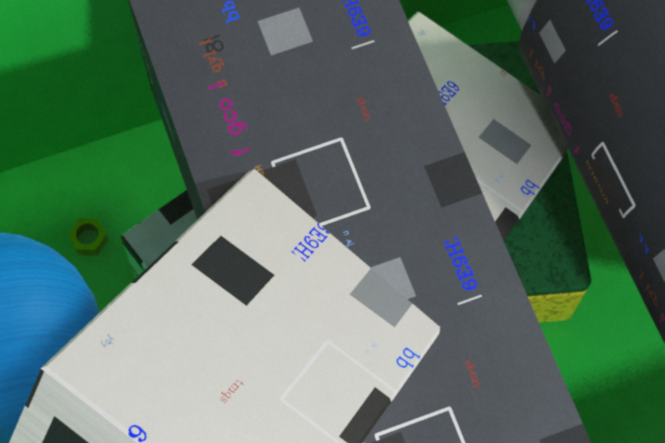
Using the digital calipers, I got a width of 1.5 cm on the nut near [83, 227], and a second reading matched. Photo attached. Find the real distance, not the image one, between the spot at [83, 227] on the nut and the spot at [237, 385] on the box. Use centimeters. 26.3 cm.
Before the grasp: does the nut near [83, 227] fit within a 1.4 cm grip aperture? No.
